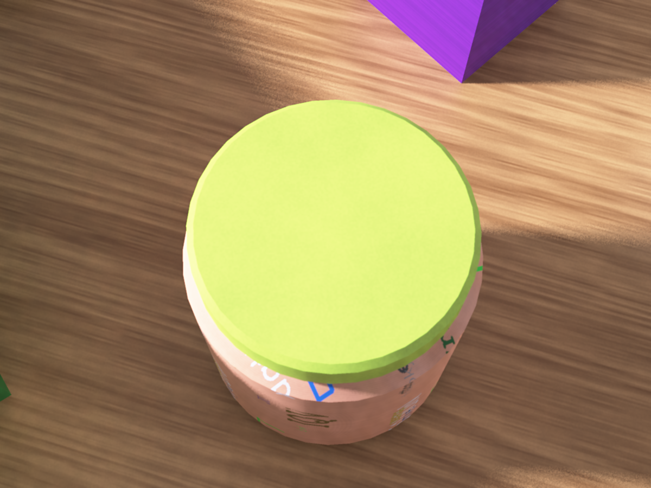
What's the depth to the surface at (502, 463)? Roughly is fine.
31 centimetres
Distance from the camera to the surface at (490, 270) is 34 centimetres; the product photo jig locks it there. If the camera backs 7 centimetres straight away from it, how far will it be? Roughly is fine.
41 centimetres
